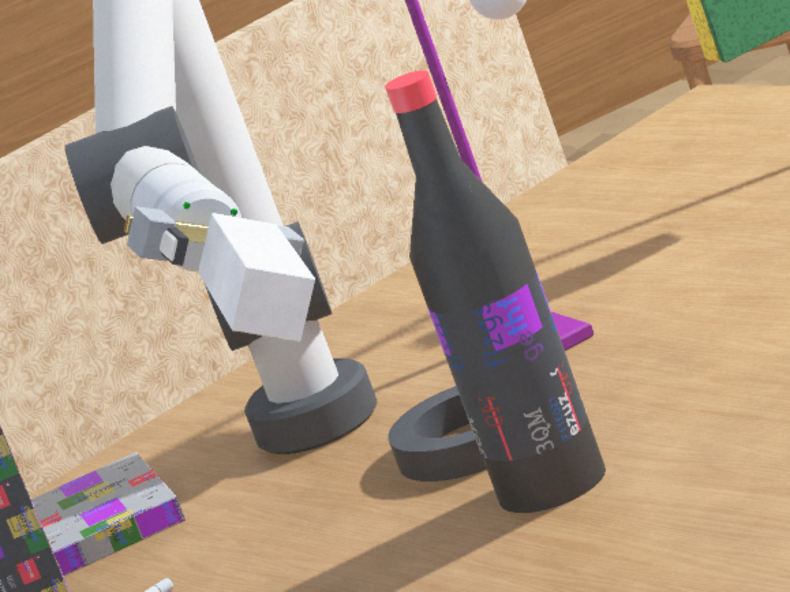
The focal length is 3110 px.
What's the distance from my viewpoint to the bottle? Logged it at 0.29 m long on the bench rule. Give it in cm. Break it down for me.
True size = 29.0 cm (given)
Opposite edges: (404, 74), (560, 505)
Size in pixels = √((560 - 404)² + (505 - 74)²) = 458 px
Depth = focal length · true size / size in pixels = 3110 · 29.0 / 458 = 196.9 cm
